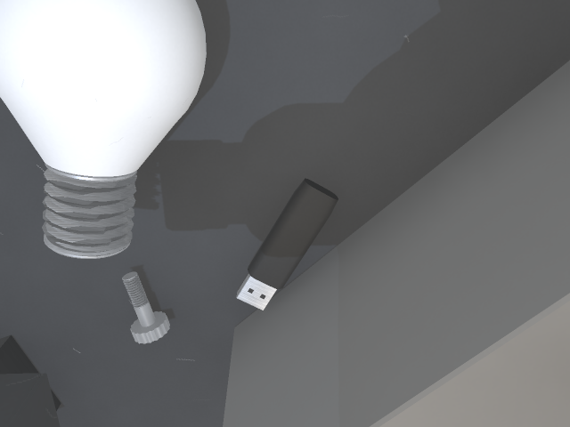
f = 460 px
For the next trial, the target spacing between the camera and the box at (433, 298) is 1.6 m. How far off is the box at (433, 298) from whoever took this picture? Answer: 0.117 m
